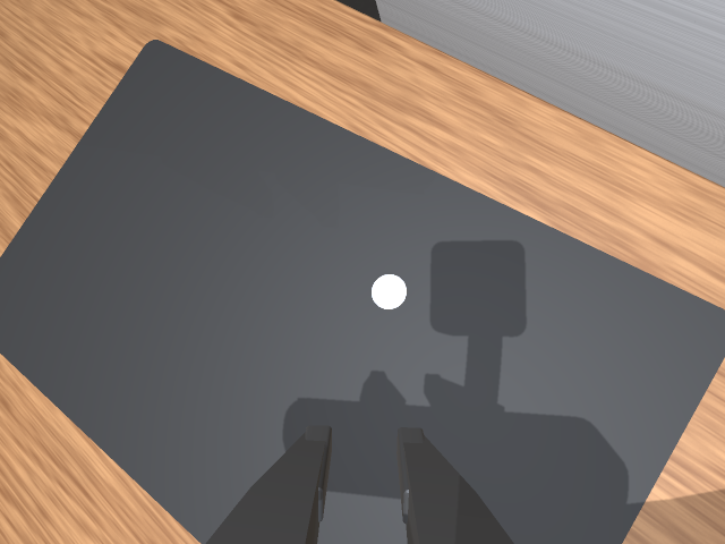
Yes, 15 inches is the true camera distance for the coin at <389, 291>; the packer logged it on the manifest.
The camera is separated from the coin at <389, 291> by 15 inches.
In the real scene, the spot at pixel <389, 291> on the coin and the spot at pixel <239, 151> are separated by 8 inches, point to point.
